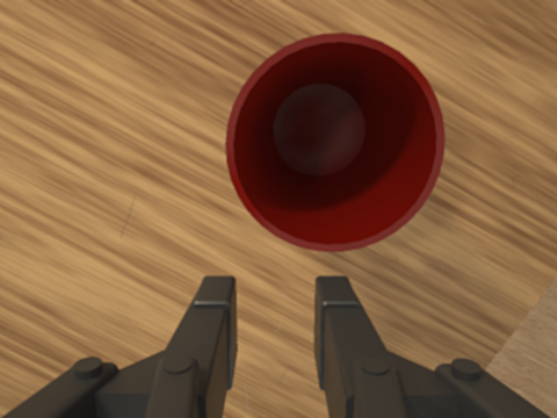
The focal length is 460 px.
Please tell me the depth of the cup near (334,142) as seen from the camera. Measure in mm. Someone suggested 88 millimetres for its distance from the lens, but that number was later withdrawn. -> 255 millimetres
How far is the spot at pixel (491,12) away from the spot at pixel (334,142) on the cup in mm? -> 104 millimetres
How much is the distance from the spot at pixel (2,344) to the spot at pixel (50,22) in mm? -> 203 millimetres
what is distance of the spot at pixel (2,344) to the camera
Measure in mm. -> 295 millimetres
